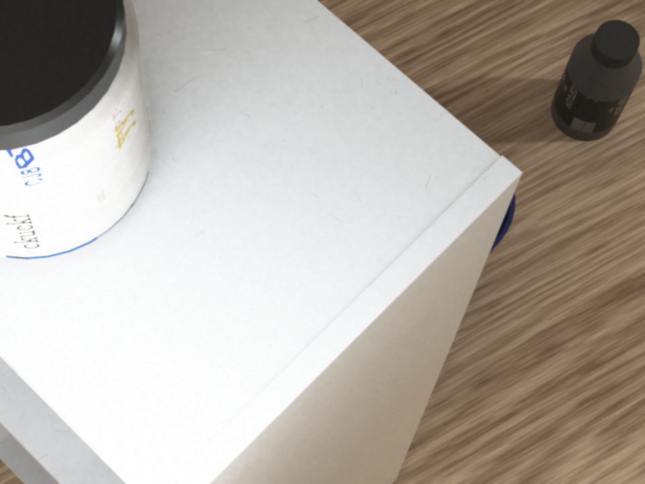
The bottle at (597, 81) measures 48 millimetres across.
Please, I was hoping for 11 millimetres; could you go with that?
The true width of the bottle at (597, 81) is 48 millimetres.
